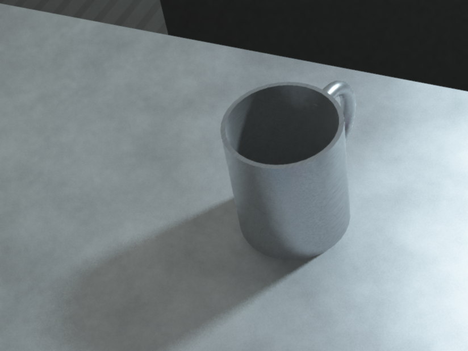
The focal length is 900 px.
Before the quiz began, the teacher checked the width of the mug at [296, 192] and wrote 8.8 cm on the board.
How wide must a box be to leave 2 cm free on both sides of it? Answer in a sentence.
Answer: It works out to 12.8 cm.
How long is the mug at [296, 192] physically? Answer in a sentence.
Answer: Along its longest axis, the mug at [296, 192] measures 13.7 cm.
